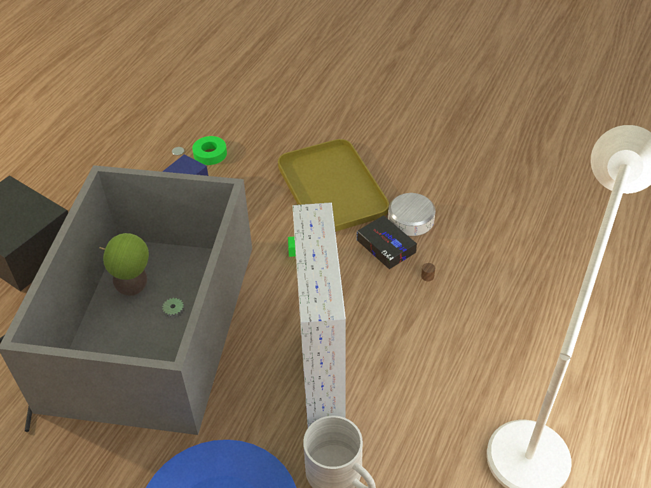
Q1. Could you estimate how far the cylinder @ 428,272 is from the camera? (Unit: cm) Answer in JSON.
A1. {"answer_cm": 138}

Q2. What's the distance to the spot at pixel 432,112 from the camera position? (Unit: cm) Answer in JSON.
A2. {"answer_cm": 171.2}

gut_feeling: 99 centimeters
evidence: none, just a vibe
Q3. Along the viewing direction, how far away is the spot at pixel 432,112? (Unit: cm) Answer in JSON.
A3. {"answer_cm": 171.2}

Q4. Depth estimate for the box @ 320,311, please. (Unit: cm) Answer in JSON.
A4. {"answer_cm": 97.9}

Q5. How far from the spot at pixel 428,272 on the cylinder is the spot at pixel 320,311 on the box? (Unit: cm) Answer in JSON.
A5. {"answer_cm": 44.1}

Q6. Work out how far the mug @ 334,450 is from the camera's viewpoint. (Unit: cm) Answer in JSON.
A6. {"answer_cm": 117.5}

